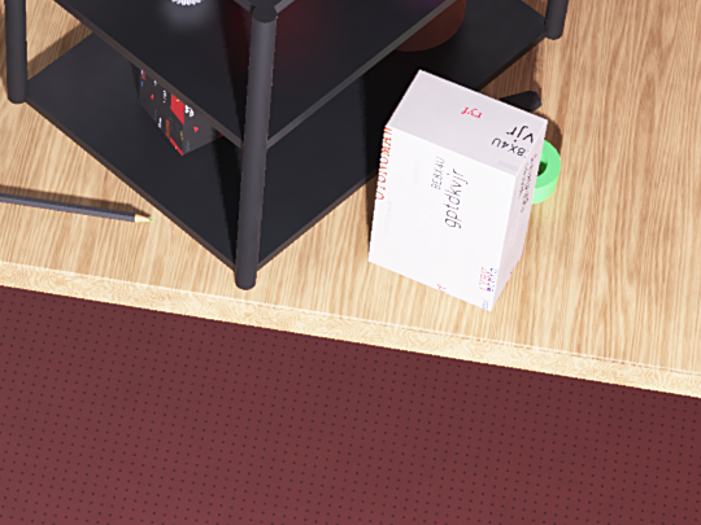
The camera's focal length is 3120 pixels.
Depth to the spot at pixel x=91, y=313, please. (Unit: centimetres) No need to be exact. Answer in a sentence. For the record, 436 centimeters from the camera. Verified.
It's 436 centimeters away.
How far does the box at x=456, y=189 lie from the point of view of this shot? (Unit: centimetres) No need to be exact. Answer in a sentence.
The camera is 302 centimeters from the box at x=456, y=189.
